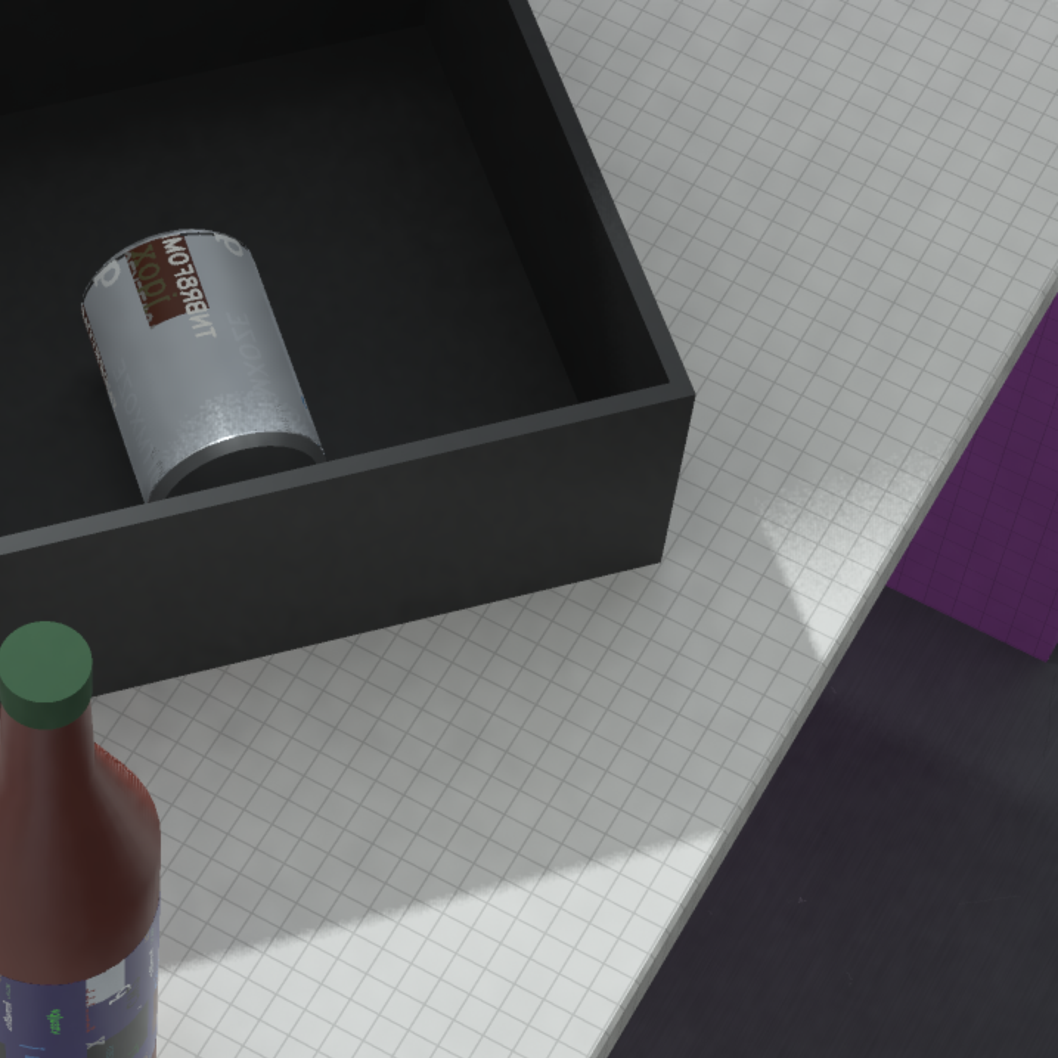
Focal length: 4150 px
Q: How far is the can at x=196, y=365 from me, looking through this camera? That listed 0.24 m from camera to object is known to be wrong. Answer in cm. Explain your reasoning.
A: Real span ≈ 7.3 cm
Opposite edges: (107, 392), (279, 335)
Span in pixels = sqrt((279 - 107)^2 + (392 - 335)^2) = 181 px
Distance = focal length * real span / span in pixels = 4150 * 7.3 / 181 = 167.4 cm
